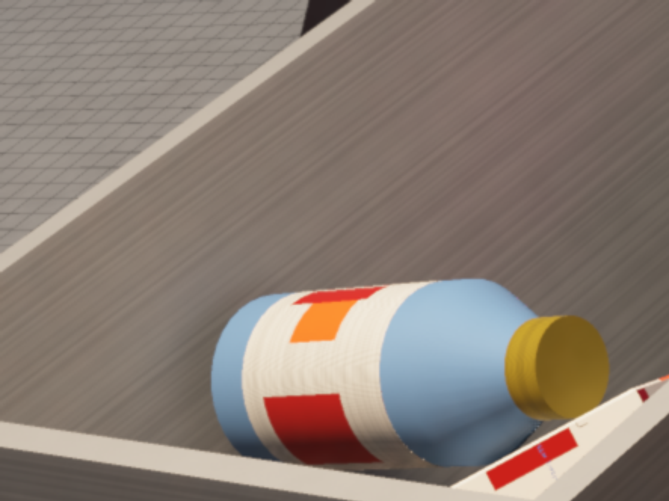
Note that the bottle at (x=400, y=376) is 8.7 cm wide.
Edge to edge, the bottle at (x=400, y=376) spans 8.7 cm.
